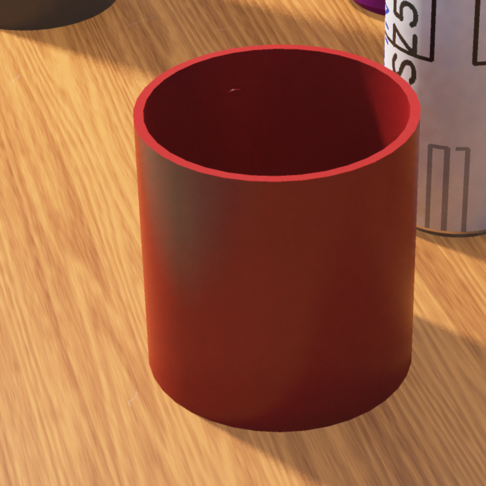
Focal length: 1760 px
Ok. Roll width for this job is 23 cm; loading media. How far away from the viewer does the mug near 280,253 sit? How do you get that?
Physical span ≈ 8.1 cm
Endpoints: (141, 238), (415, 238)
Apparent span = 415 - 141 = 274 px
Distance = focal length × physical span / apparent span = 1760 × 8.1 / 274 = 52.0 cm
